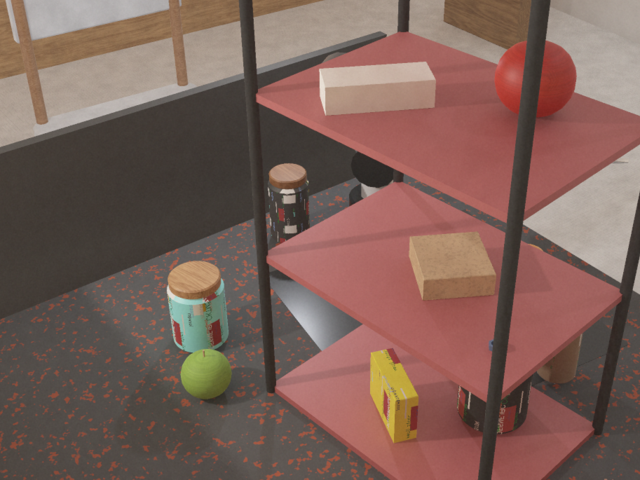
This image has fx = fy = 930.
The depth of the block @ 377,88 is 945 millimeters.
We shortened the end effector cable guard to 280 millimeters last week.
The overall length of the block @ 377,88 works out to 120 millimeters.
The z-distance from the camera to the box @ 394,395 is 1120 millimeters.
